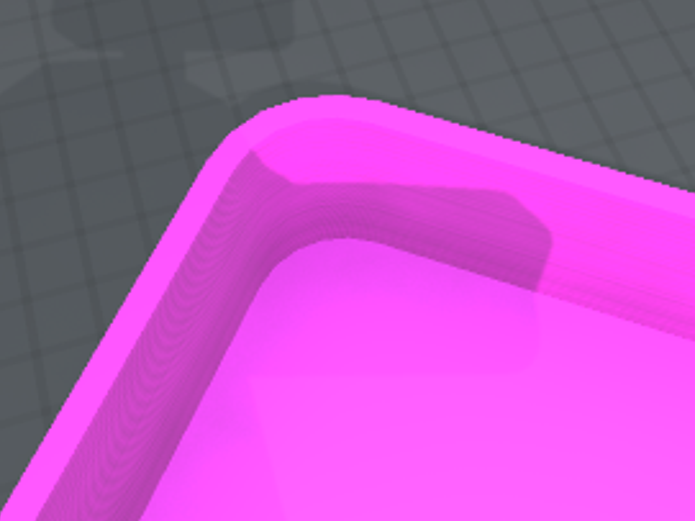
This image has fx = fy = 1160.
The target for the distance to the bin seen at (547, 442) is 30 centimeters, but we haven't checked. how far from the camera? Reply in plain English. Roughly 34.1 centimeters from the viewpoint.
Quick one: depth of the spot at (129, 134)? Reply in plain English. Depth: 41.3 centimeters.
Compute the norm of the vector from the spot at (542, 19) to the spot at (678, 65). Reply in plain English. ~5.4 centimeters
